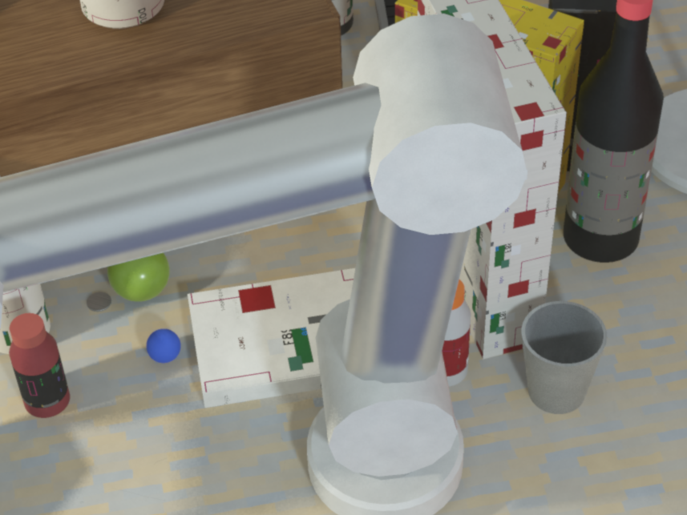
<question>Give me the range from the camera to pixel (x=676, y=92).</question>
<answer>163.4 centimeters</answer>
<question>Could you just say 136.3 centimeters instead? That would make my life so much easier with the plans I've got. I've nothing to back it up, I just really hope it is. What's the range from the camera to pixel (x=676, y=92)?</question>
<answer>163.4 centimeters</answer>
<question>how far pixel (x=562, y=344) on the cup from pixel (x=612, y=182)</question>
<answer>16.1 centimeters</answer>
